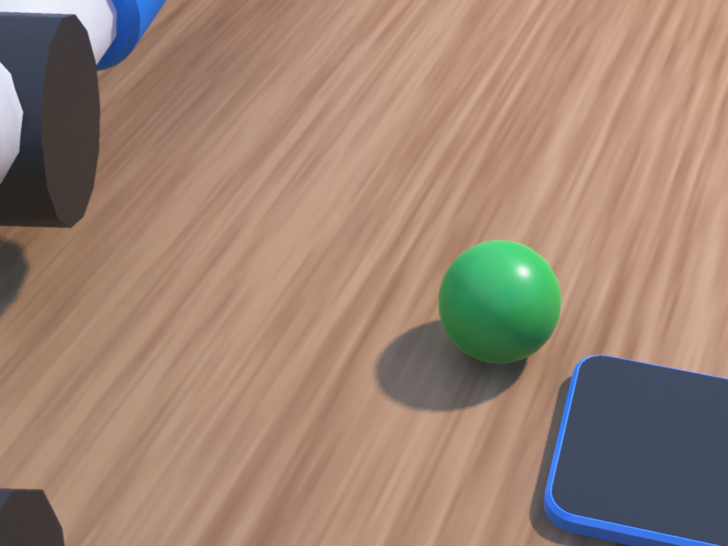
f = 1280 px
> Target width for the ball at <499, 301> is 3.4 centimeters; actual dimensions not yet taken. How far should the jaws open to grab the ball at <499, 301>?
4.2 centimeters
